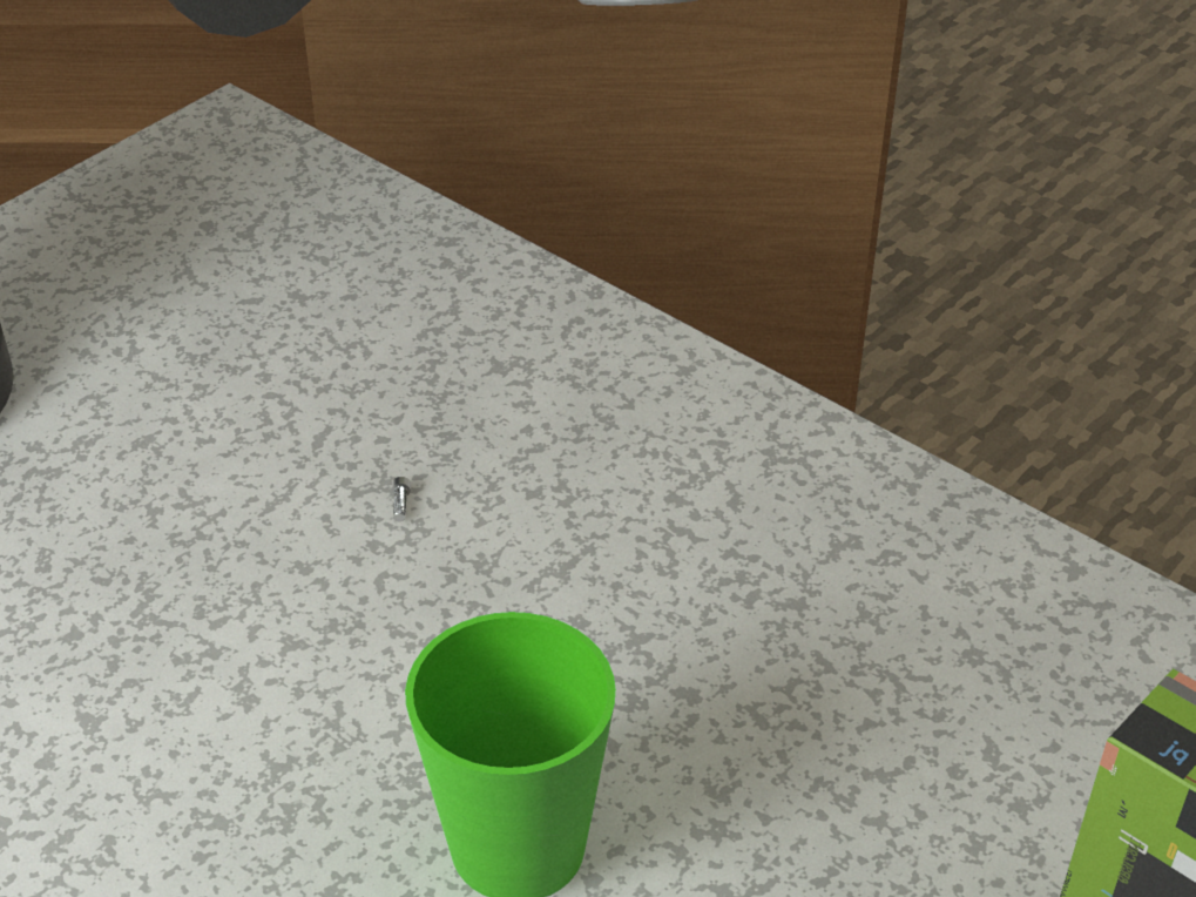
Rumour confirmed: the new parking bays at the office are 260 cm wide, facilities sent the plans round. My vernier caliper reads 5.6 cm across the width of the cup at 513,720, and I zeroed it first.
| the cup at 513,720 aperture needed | 5.6 cm. |
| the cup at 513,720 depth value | 58.1 cm. |
